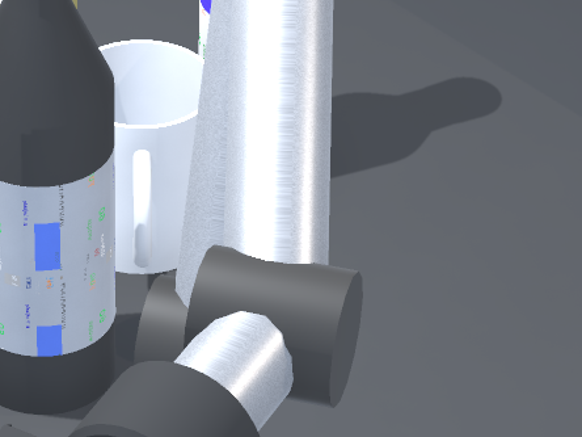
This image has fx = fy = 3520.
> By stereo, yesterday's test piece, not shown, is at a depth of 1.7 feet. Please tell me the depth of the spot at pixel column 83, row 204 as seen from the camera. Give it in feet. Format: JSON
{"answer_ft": 5.8}
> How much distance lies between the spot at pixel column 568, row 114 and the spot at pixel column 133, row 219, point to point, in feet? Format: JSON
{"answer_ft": 1}
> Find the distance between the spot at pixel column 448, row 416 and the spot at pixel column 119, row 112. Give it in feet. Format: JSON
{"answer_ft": 0.9}
